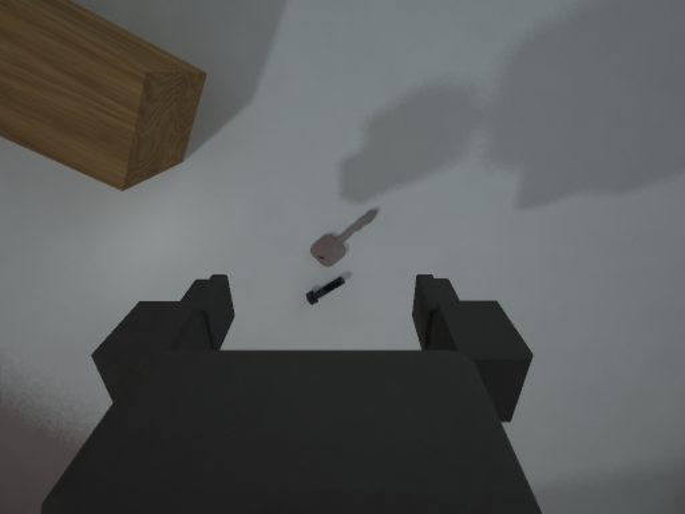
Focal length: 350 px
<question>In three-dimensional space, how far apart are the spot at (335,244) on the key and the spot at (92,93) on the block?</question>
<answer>~145 millimetres</answer>
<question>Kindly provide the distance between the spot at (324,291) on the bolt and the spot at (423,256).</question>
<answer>~73 millimetres</answer>
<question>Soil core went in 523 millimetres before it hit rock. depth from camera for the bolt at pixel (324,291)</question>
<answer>~244 millimetres</answer>
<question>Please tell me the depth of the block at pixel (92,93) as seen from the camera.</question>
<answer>~141 millimetres</answer>
